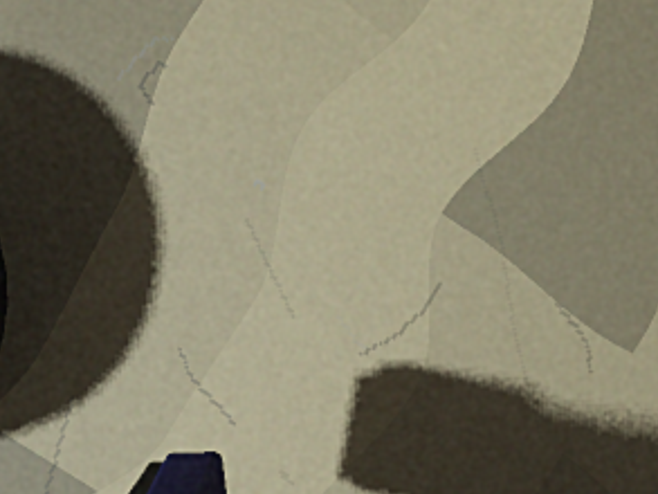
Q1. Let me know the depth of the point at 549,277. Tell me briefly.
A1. Around 15 centimetres.

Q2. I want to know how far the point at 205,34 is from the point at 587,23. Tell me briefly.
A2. Roughly 6 centimetres.

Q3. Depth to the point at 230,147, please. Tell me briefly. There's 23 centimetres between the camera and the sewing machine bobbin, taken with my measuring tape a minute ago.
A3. 16 centimetres or so.

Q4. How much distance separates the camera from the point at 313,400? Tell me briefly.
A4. That's 16 centimetres.

